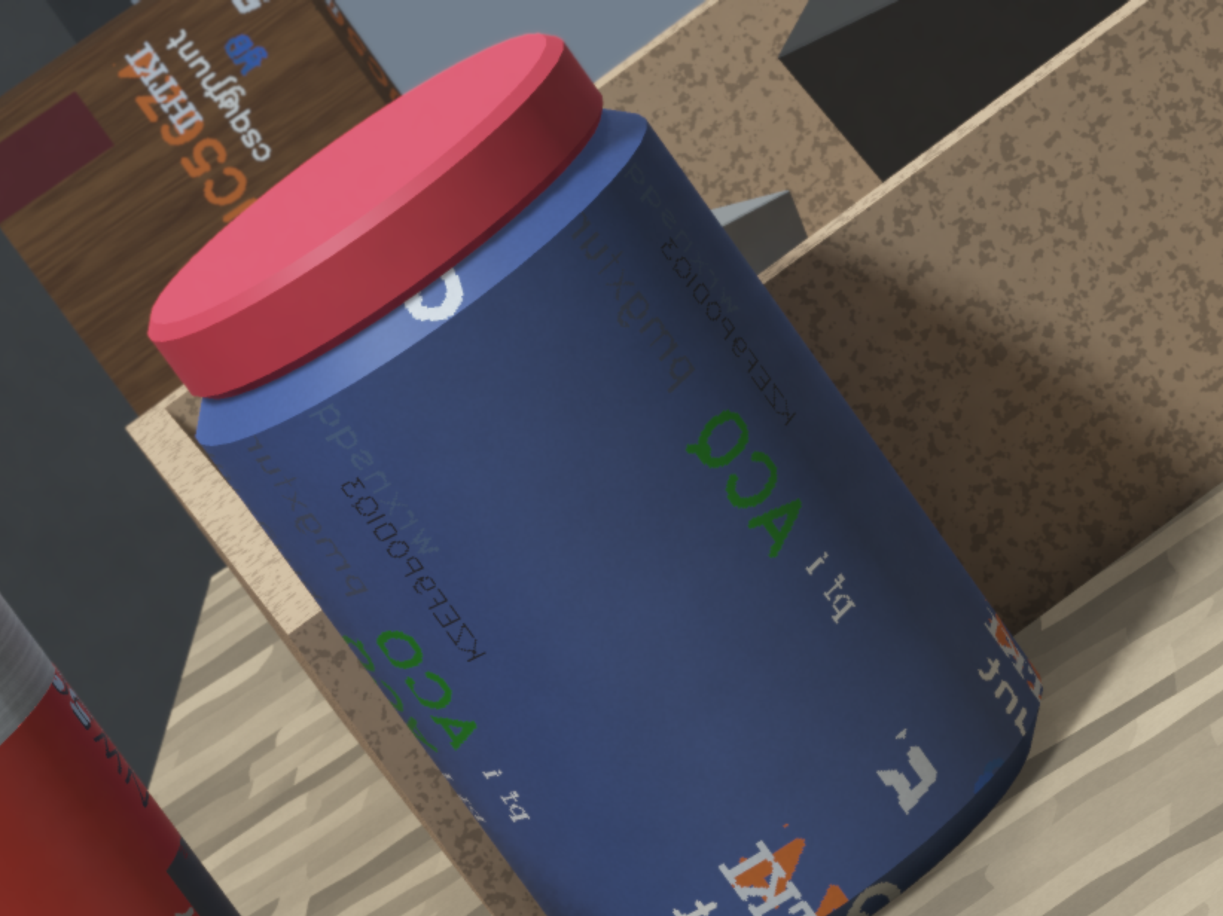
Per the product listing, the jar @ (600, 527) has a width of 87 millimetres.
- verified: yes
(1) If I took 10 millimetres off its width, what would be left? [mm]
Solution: 77
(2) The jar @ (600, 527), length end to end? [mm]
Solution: 155
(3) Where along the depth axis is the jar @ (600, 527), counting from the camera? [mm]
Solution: 1092
